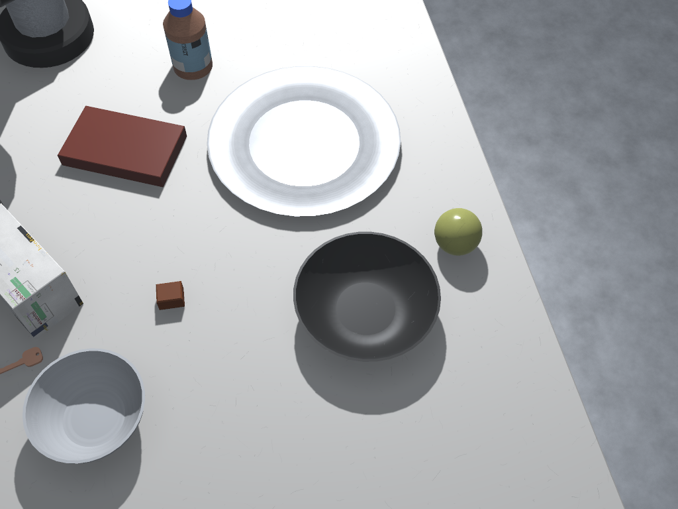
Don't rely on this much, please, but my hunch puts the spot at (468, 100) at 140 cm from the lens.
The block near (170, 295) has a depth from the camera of 89 cm.
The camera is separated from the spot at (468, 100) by 191 cm.
